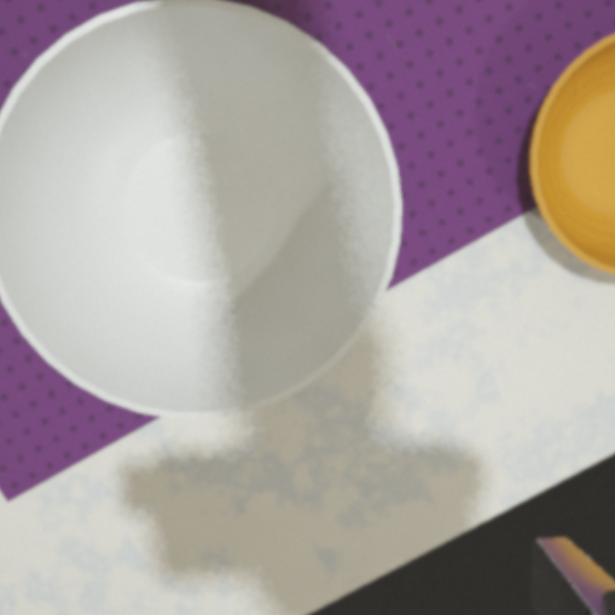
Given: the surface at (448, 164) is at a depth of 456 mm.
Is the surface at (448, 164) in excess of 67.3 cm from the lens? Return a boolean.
False
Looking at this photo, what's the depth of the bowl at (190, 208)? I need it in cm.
Depth: 44.6 cm.
